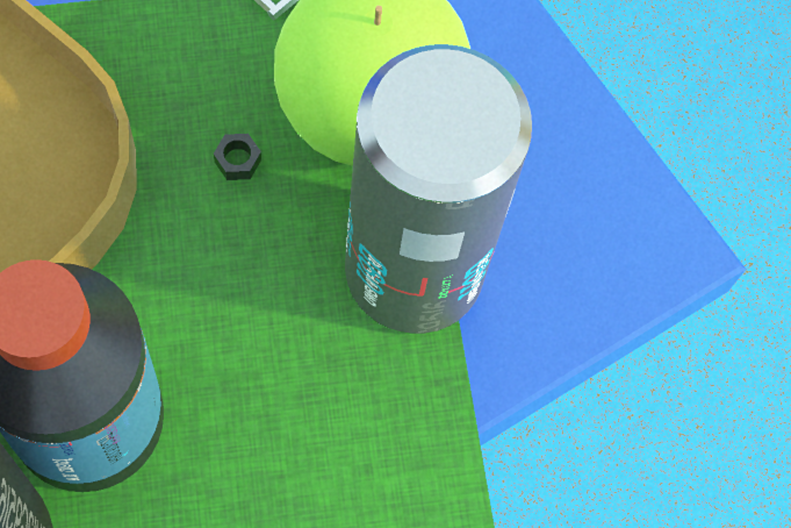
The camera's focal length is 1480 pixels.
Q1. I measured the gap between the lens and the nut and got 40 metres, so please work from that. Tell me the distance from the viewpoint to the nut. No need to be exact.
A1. It looks closer to 0.58 metres, so I'd double-check that 40 metres.

